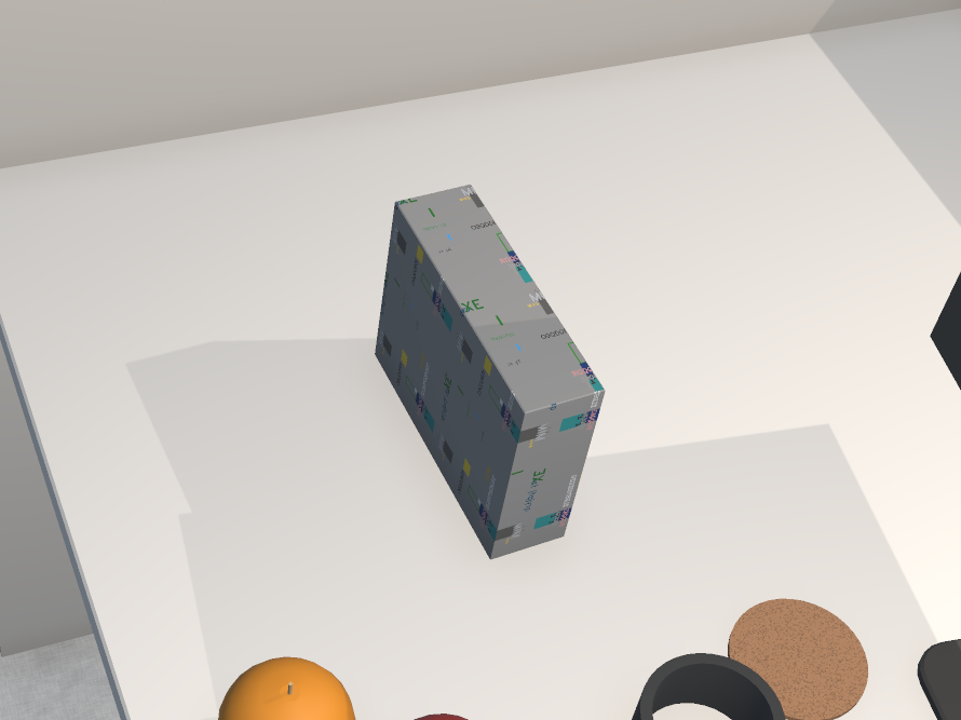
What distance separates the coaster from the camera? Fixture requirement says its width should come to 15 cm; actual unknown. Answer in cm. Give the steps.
Real size ~ 9.2 cm
Edges: (754, 605), (850, 708)
Apparent size = sqrt((850 - 754)**2 + (708 - 605)**2) = 141 px
Focal length ~ 1780 px
Distance = focal length * real size / apparent size = 1780 * 9.2 / 141 = 116.1 cm
